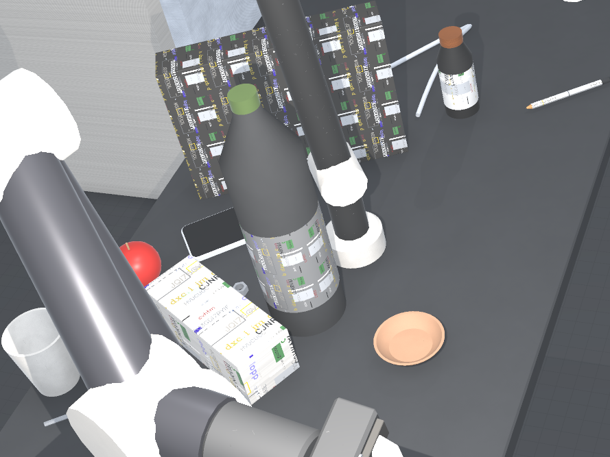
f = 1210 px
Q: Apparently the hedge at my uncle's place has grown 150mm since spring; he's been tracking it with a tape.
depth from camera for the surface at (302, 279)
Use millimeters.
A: around 1307mm
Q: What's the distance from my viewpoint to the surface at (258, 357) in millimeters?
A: around 1282mm
